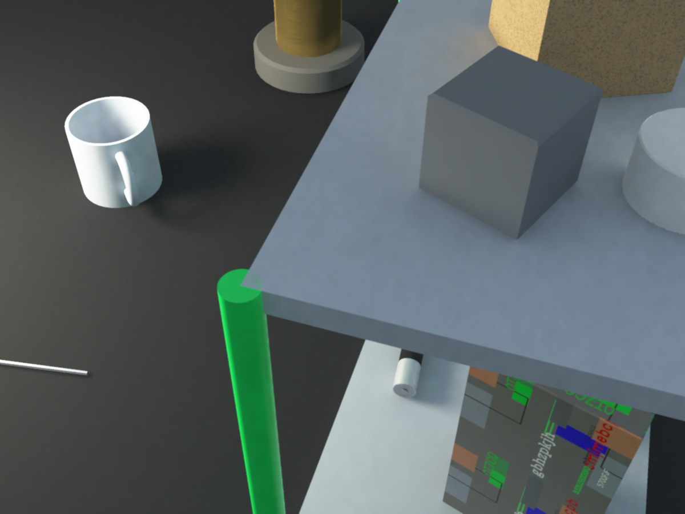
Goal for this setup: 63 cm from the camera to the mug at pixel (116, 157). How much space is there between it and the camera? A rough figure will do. 74 cm
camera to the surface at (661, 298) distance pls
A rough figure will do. 32 cm
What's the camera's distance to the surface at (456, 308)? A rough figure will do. 31 cm
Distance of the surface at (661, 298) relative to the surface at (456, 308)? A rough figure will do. 8 cm
